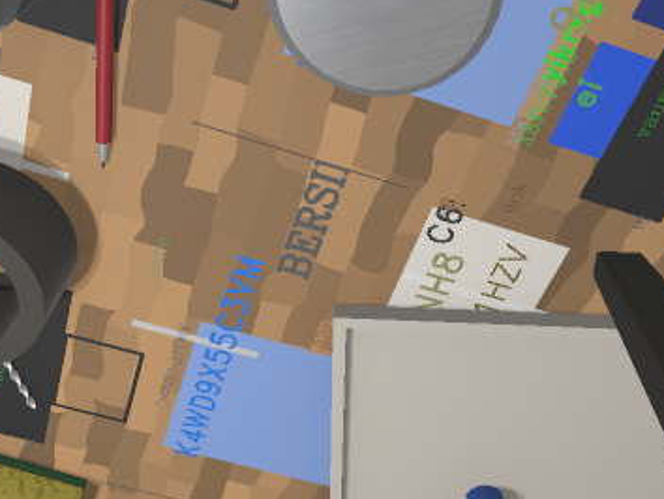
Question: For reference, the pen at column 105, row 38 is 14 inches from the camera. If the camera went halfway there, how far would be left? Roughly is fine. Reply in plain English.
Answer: It works out to 7 inches.

